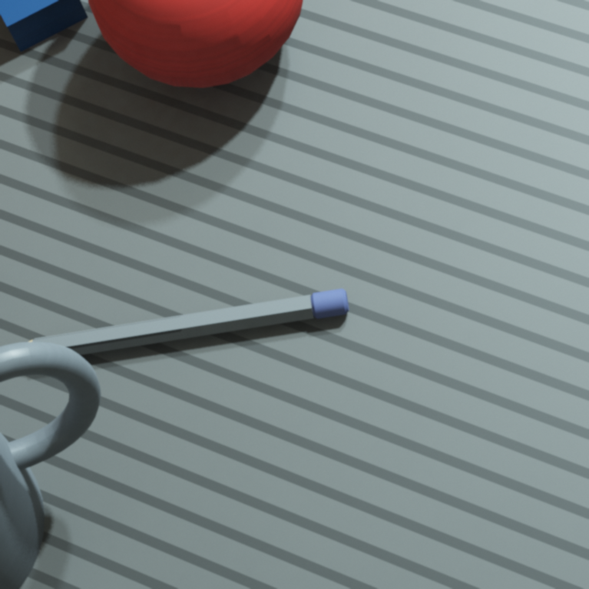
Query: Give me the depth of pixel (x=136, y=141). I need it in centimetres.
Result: 71
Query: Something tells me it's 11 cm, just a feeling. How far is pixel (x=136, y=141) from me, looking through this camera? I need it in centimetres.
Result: 71
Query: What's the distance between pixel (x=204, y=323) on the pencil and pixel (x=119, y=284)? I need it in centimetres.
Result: 4
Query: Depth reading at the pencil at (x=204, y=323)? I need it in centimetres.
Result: 67
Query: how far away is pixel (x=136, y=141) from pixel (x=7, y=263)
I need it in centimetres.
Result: 6
